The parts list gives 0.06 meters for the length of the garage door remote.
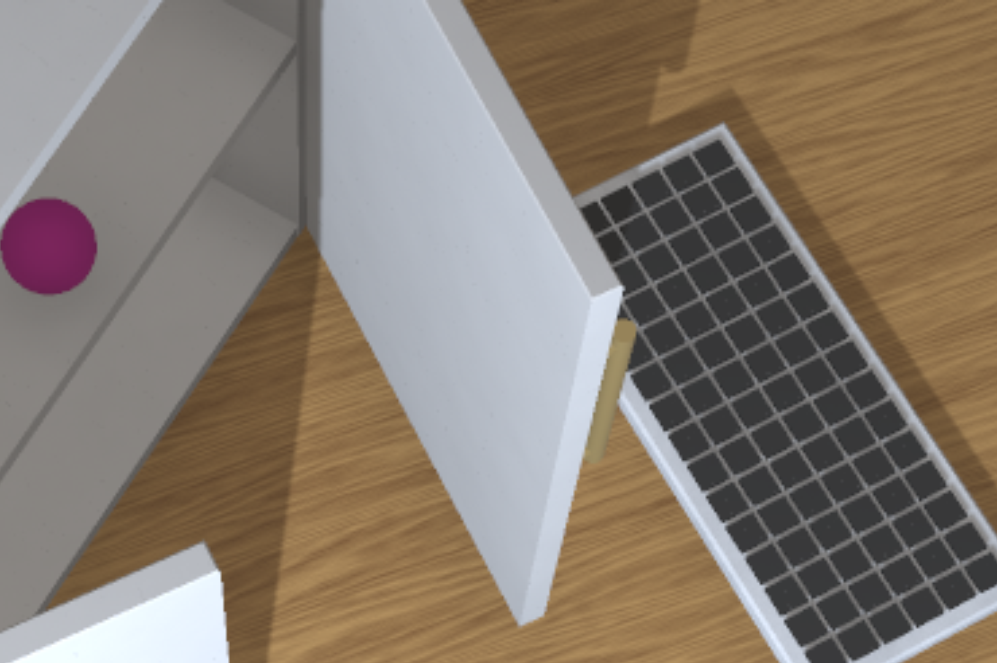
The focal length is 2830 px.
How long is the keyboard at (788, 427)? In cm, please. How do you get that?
Distance from the camera ≈ 145.9 cm
Endpoints: (623, 173), (921, 651)
Span in pixels = sqrt((921 - 623)^2 + (651 - 173)^2) = 563 px
True span = distance from the camera * span in pixels / focal length = 145.9 * 563 / 2830 = 29.0 cm
